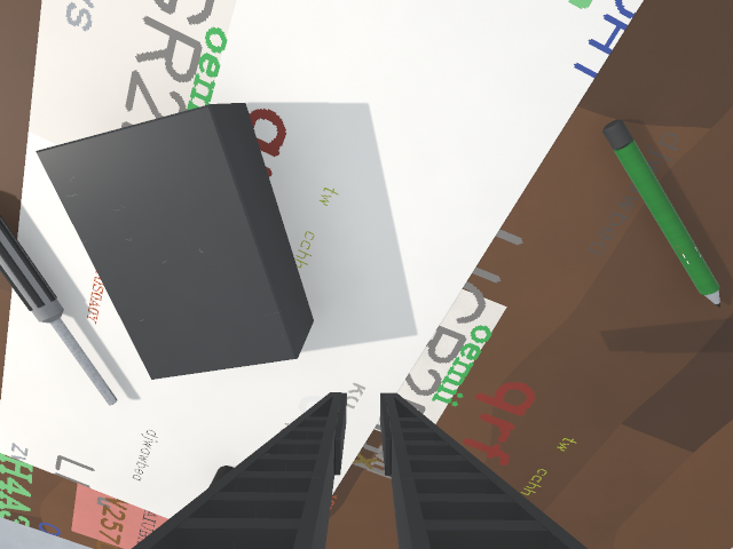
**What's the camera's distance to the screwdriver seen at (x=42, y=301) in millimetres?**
about 220 mm

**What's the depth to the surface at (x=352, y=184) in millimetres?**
about 191 mm

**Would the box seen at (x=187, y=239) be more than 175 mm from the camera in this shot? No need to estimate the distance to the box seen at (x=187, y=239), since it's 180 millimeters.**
yes

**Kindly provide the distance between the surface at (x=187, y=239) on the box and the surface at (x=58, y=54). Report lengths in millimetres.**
about 108 mm

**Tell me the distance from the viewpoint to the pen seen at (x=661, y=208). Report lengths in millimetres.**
about 186 mm

